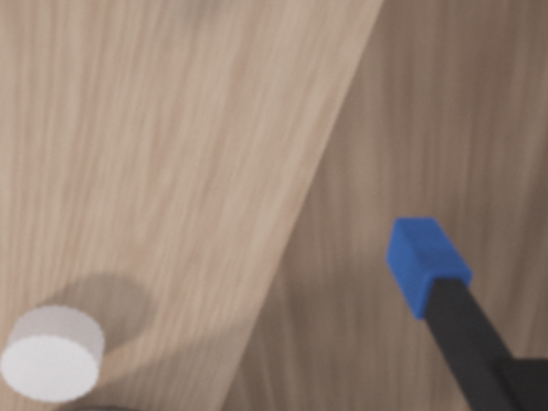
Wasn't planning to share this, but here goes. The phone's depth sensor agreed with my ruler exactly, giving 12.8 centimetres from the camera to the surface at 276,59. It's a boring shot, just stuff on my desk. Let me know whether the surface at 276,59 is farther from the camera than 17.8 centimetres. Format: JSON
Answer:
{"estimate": false}
